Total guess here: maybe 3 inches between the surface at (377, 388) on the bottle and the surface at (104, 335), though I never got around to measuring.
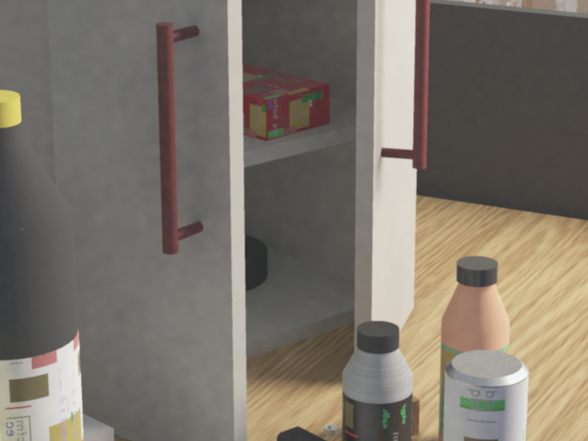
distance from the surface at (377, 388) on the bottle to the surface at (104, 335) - 9 inches
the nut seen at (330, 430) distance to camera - 53 inches
